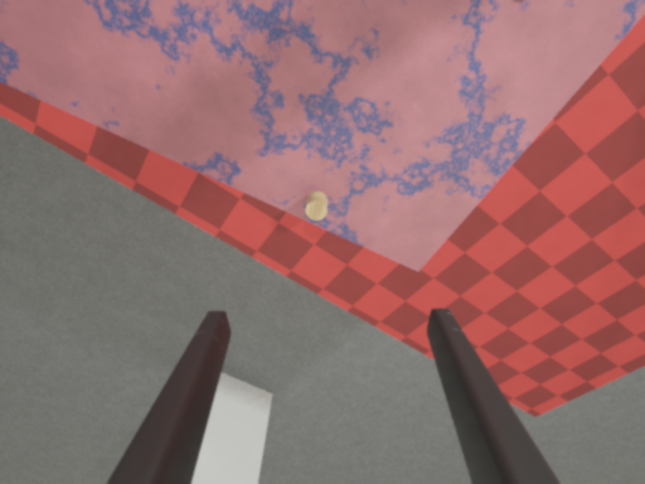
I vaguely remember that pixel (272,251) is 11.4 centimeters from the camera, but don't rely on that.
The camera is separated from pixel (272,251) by 43.5 centimeters.
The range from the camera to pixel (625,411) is 180.8 centimeters.
